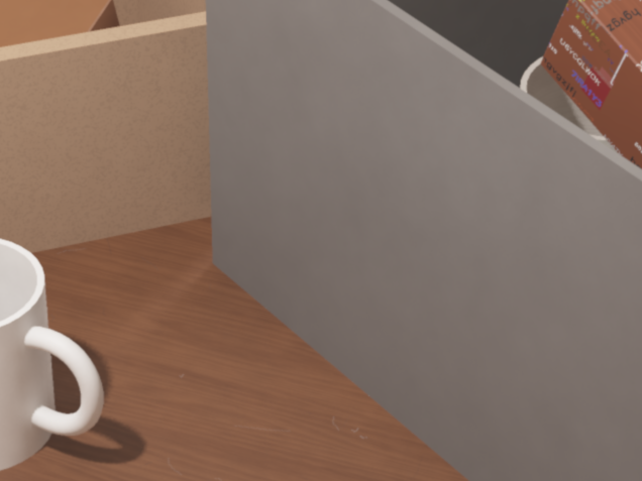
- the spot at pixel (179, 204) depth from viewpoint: 48 inches
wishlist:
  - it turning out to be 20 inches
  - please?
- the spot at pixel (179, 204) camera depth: 48 inches
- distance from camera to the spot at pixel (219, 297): 46 inches
